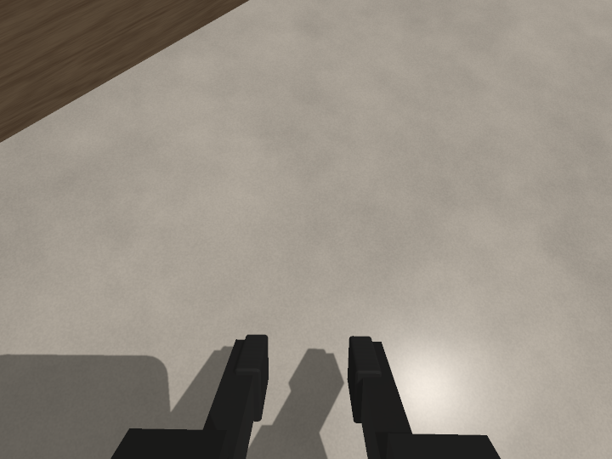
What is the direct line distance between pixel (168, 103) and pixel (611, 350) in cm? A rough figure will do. ~20 centimeters.
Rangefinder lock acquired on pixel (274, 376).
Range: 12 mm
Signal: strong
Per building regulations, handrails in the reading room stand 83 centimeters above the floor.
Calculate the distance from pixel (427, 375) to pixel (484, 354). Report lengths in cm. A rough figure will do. ~2 centimeters.
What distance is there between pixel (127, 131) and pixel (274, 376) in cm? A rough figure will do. ~12 centimeters.
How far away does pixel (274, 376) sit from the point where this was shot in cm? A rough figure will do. About 12 centimeters, going by the photo. Is 12 mm a typo?
